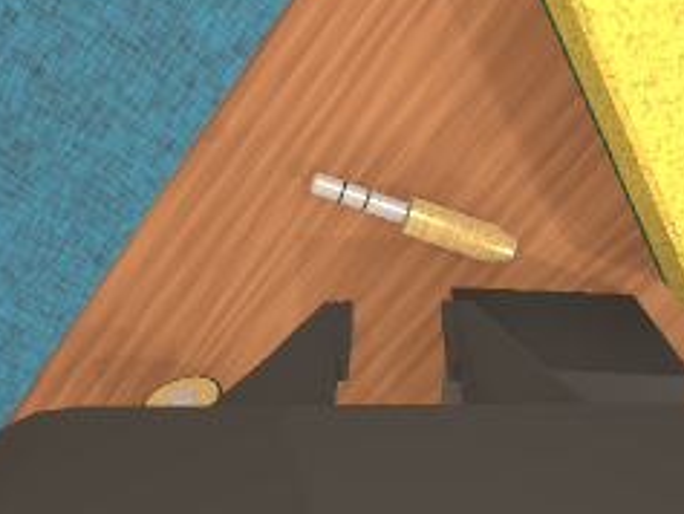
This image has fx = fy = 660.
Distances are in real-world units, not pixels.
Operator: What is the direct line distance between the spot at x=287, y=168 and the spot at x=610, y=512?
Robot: 153 mm
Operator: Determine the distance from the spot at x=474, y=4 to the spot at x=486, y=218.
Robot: 63 mm
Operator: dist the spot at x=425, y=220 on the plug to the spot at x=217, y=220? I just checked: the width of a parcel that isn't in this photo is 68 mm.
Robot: 65 mm
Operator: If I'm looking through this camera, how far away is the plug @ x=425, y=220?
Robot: 191 mm
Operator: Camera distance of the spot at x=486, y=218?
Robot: 201 mm
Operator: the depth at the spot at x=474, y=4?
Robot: 176 mm
